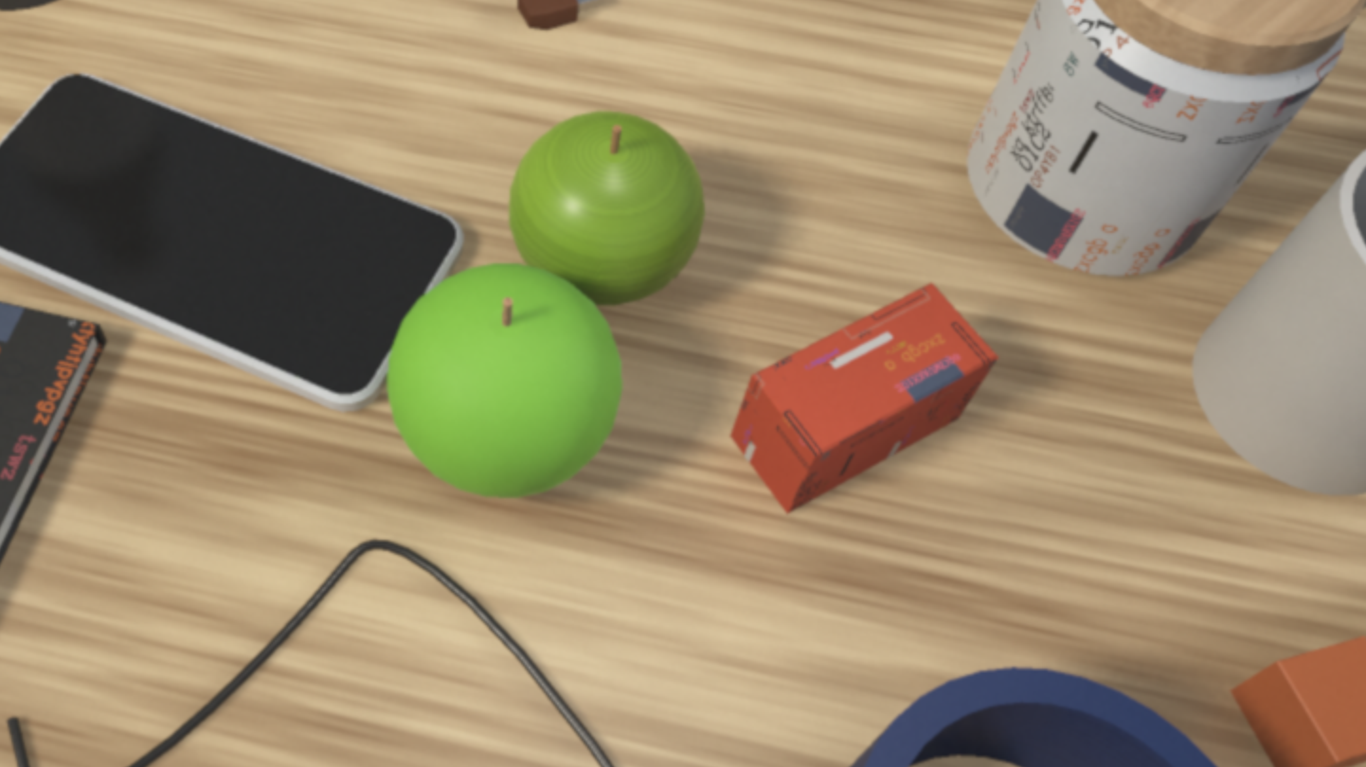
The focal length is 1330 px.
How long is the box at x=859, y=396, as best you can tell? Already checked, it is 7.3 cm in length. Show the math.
Actual size = 7.3 cm, as given
Answer: 7.3 cm
